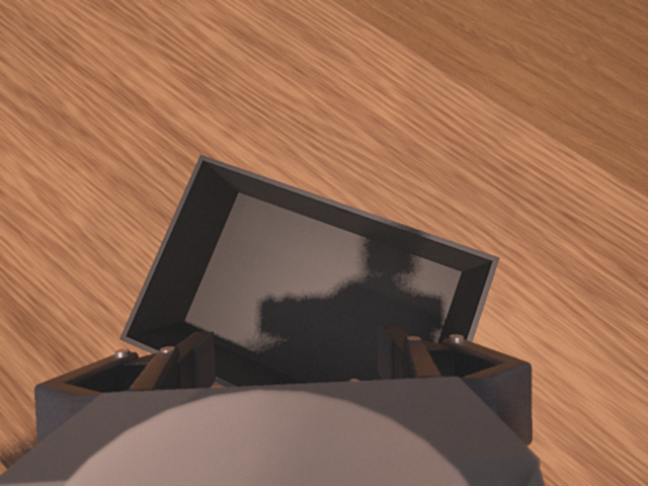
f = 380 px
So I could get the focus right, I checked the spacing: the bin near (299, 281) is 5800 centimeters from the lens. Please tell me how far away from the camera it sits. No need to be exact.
Roughly 32 centimeters. The 5800 centimeters figure must have the wrong number or unit.
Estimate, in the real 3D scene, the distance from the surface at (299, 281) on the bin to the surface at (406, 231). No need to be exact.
That's roughly 11 centimeters.
